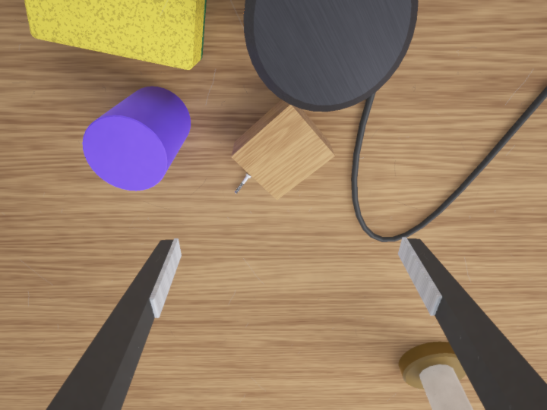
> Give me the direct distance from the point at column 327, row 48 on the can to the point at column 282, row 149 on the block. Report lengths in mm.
123 millimeters.
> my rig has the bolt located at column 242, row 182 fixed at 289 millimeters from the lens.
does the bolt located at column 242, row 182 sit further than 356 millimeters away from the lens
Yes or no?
No.
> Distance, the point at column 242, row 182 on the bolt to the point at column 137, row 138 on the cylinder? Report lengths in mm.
112 millimeters.
